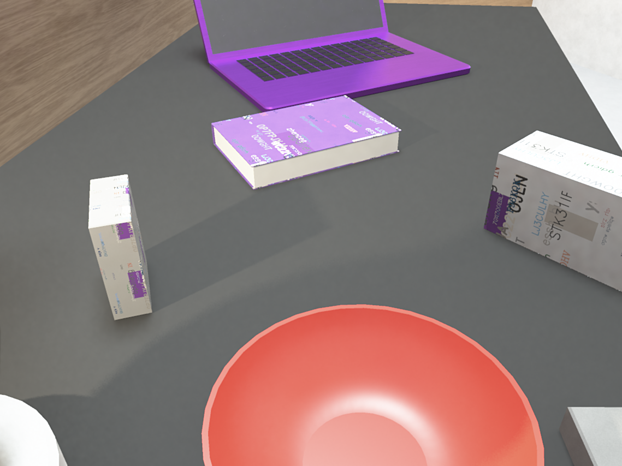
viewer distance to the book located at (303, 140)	0.6 meters
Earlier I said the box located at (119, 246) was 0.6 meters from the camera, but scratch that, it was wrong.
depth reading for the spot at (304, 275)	0.452 meters
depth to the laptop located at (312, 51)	0.917 meters
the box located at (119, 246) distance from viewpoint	0.377 meters
